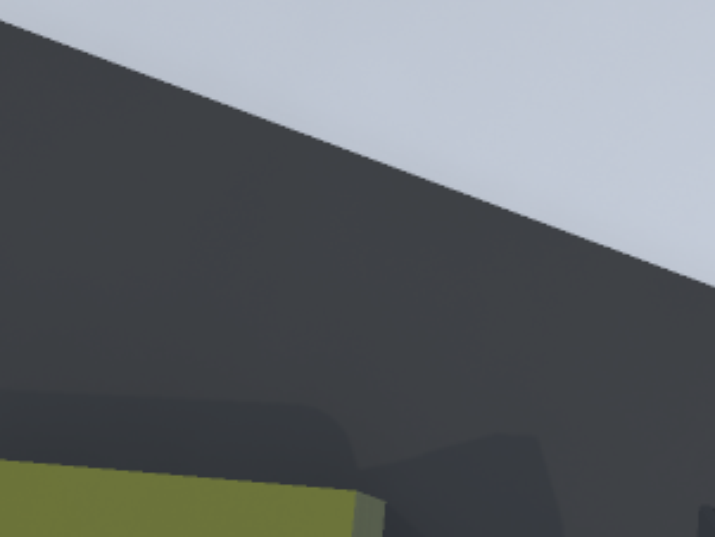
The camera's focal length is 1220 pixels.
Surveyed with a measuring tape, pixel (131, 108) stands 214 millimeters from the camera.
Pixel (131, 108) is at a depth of 214 millimeters.
